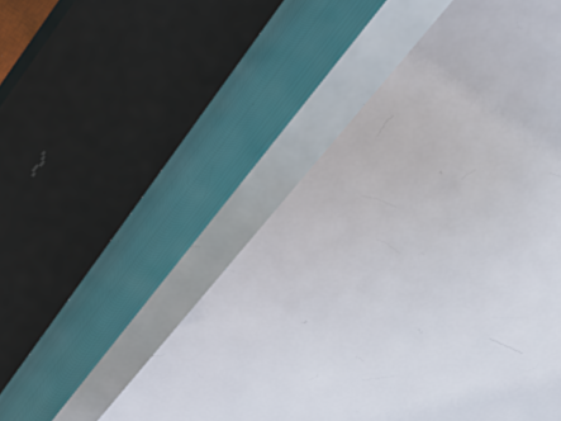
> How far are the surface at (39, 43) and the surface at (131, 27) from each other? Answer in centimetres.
It's about 1.5cm.
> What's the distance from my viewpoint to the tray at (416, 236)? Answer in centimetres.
The camera is 13cm from the tray at (416, 236).
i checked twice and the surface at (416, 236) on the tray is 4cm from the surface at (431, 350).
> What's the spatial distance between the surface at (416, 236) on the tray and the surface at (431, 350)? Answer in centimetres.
It's 4cm, as stated.
